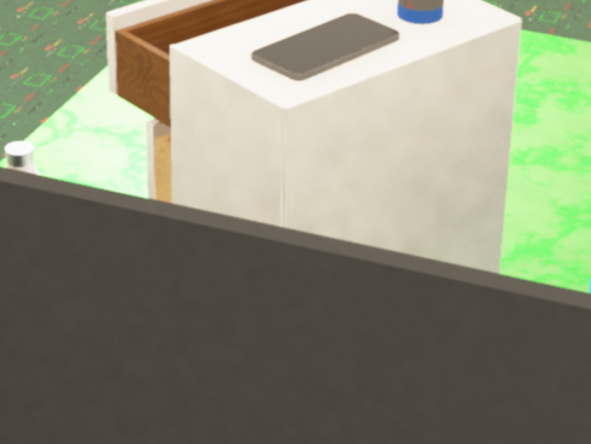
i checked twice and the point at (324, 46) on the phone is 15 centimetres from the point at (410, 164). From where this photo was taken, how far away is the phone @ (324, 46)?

The depth of the phone @ (324, 46) is 175 centimetres.

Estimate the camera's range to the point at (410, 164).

In camera coordinates, the point at (410, 164) has a depth of 181 centimetres.

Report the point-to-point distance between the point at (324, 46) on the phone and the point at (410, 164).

Going straight from the point at (324, 46) on the phone to the point at (410, 164) covers 15 centimetres.

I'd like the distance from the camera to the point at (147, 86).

The point at (147, 86) sits 184 centimetres from the camera.

